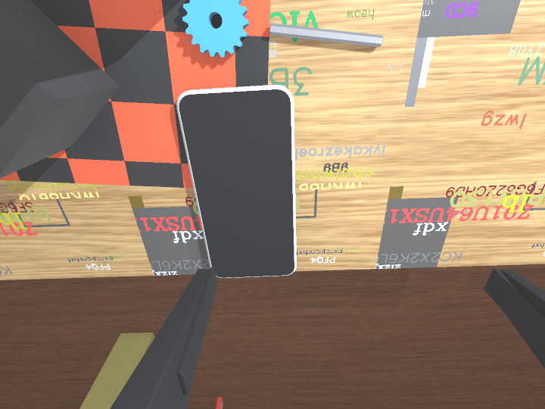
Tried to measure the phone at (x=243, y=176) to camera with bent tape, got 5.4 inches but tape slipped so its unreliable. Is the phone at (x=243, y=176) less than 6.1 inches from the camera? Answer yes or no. No.
